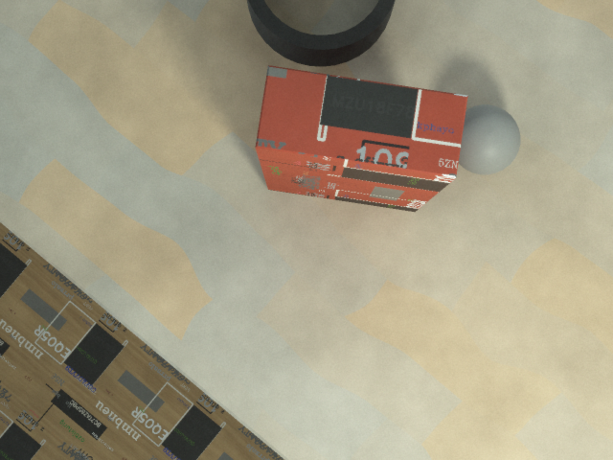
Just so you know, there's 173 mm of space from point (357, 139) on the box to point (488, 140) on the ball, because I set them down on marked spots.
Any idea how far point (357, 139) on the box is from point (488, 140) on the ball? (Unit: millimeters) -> 173 mm.
